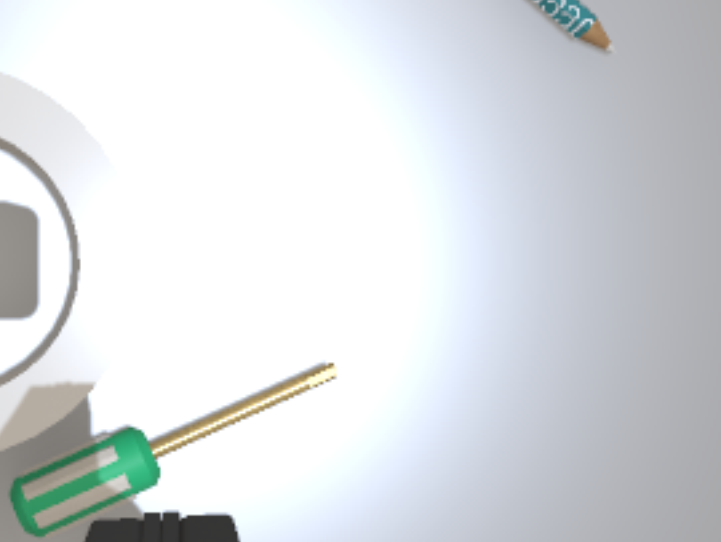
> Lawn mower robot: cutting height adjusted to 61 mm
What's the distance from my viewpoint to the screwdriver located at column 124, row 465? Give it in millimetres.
340
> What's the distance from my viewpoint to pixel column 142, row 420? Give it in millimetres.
362
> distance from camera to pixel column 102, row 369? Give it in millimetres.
312
